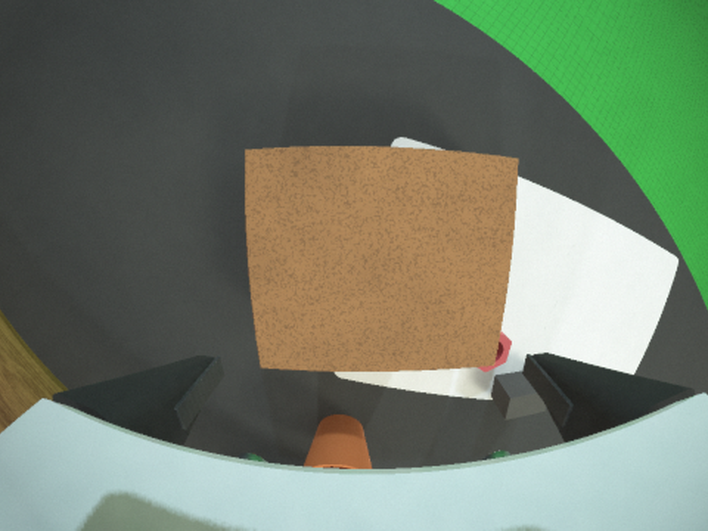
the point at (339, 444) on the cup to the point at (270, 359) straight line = 11.7 cm.
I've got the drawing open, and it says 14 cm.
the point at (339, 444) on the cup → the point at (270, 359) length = 14 cm.
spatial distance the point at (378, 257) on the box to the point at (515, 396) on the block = 23.6 cm.
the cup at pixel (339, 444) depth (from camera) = 29.4 cm.
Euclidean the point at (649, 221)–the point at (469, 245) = 33.6 cm.
